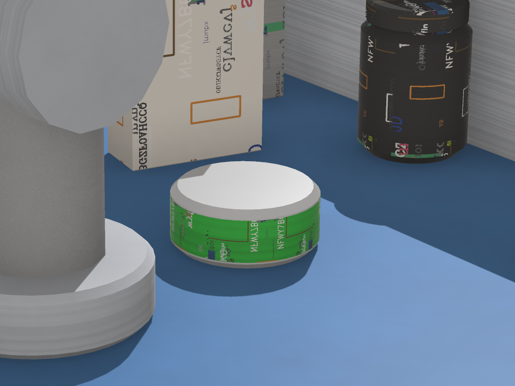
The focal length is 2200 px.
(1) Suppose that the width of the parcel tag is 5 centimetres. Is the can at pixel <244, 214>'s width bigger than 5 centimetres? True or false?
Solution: True.
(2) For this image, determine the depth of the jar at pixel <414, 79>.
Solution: Estimated at 135 centimetres.
